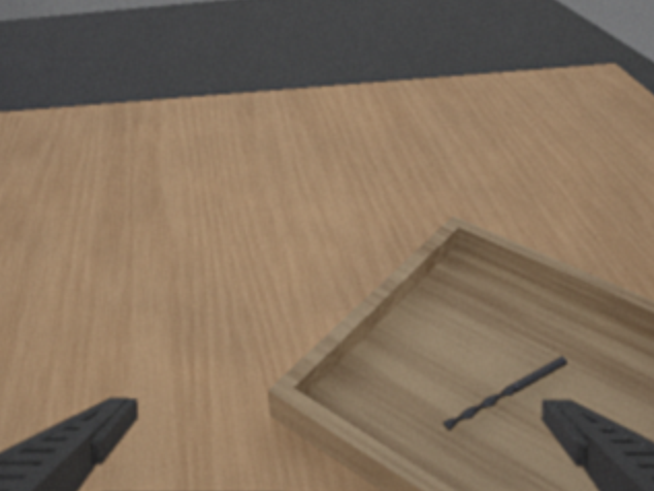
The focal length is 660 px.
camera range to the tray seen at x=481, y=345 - 24.1cm.
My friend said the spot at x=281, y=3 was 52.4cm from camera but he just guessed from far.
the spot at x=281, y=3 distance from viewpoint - 52.3cm.
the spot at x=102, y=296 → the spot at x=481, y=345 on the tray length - 15cm.
